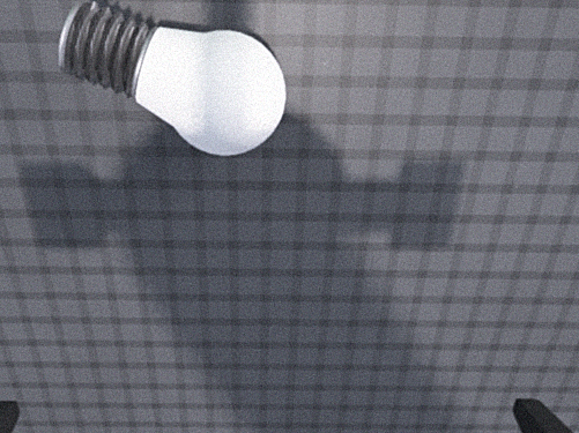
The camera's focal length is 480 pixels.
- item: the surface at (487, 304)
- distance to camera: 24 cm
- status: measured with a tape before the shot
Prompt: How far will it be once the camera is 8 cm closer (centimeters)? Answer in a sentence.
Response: That comes to 16 cm.

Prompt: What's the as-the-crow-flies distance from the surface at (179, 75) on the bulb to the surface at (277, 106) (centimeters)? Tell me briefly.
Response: 3 cm

